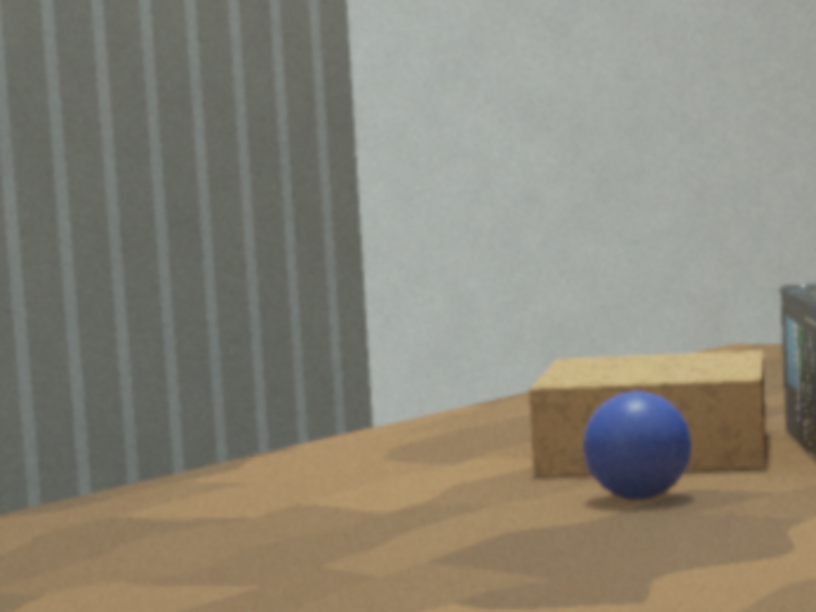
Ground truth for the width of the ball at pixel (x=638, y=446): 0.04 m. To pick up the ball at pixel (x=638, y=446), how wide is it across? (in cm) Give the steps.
Real span: about 4.0 cm (given)
So the width is 4.0 cm.
